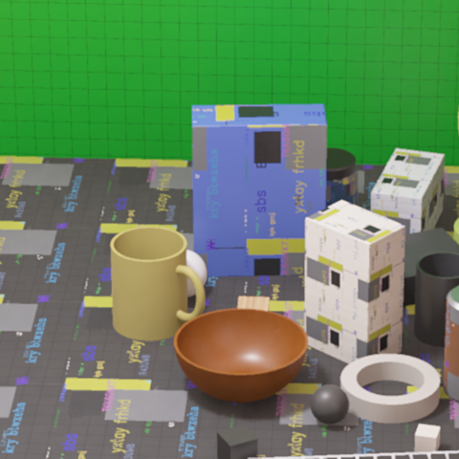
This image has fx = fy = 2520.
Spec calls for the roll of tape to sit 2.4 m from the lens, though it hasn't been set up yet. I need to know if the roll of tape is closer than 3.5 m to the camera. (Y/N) Y
